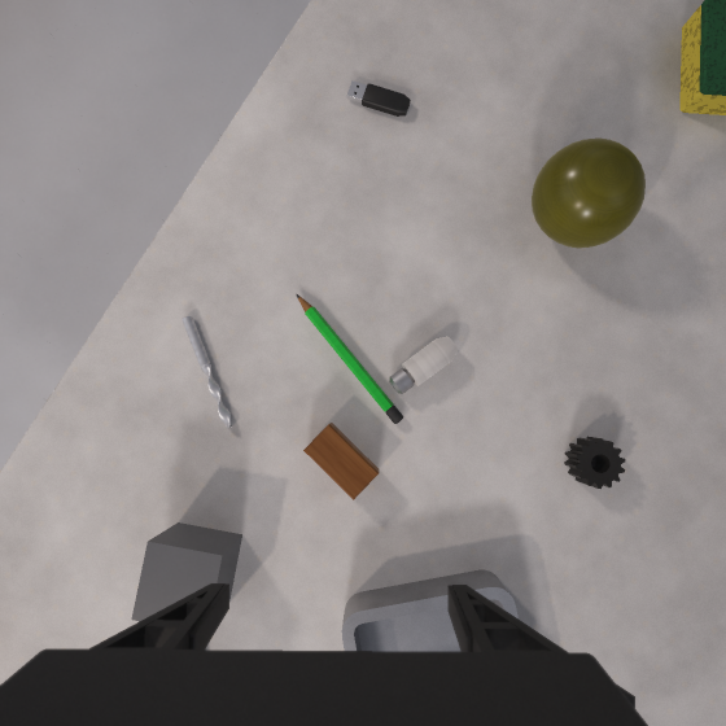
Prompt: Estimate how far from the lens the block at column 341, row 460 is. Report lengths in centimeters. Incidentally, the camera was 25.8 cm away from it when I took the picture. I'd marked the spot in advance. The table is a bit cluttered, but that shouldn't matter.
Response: 25.8

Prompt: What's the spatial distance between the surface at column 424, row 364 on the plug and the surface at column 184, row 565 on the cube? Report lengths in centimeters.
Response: 15.9

